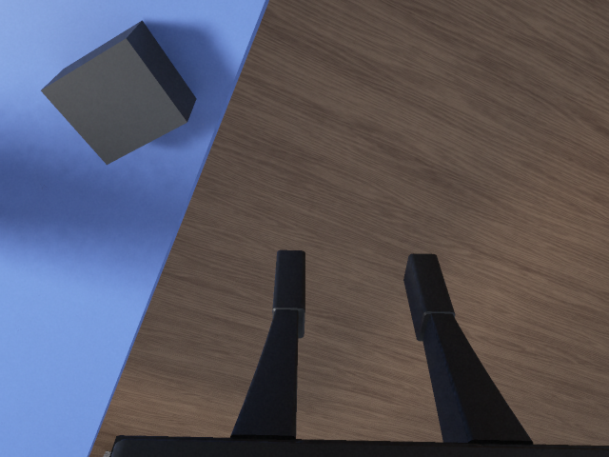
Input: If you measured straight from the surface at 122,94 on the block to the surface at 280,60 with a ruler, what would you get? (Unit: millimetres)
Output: 889 millimetres
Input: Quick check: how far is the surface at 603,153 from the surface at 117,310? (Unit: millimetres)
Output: 1274 millimetres
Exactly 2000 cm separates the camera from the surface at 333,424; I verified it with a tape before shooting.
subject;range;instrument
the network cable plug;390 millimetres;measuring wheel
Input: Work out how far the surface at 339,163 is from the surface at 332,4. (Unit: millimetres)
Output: 380 millimetres
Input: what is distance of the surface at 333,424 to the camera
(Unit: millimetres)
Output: That 2000 cm doesn't fit this picture. I'd estimate 1992 millimetres.
